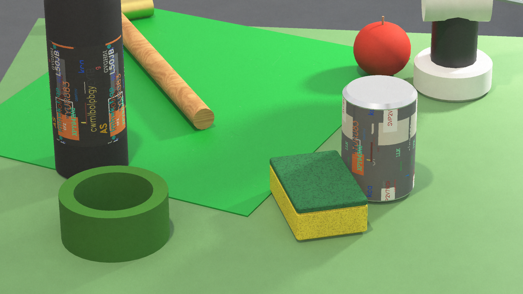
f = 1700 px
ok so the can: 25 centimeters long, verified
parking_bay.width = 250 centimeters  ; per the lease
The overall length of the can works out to 25 centimeters.
